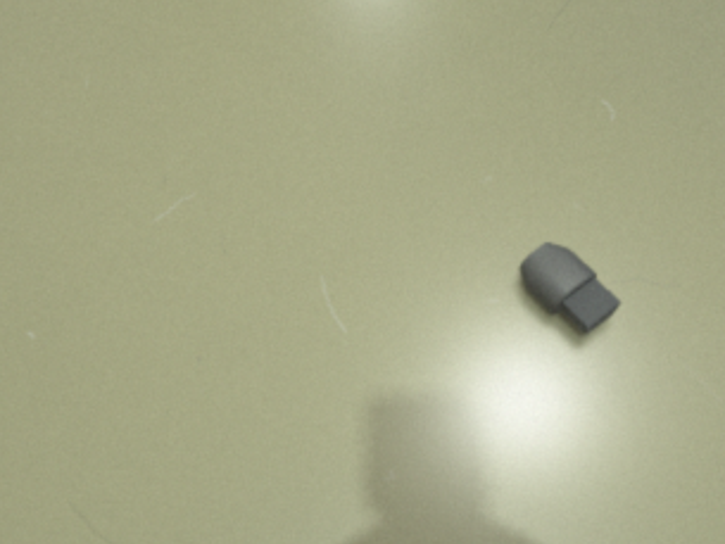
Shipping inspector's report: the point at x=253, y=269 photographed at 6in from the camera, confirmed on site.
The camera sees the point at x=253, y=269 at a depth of 6in.
